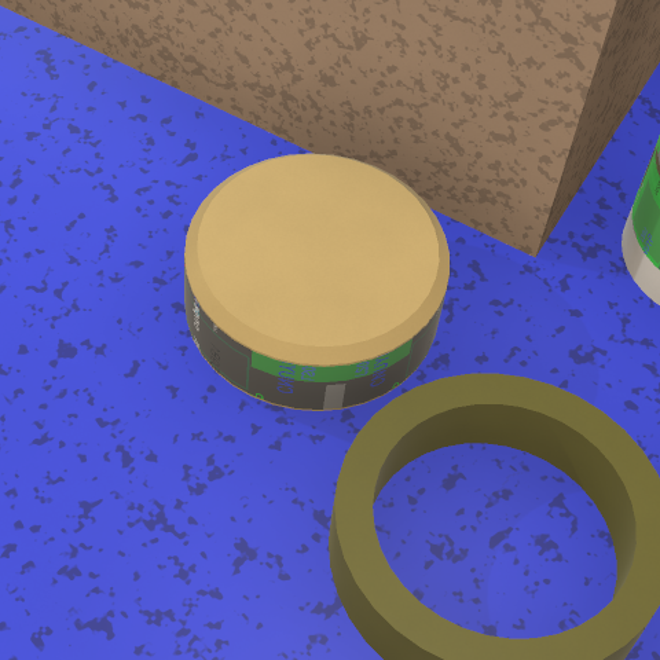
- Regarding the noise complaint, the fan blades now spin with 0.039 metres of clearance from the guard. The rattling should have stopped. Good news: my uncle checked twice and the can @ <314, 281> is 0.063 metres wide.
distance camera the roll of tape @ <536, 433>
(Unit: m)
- 0.349 meters
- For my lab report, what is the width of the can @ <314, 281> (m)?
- 0.063 meters
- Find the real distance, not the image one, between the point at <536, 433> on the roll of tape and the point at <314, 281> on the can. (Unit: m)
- 0.064 meters
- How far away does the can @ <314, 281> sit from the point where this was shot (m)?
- 0.353 meters
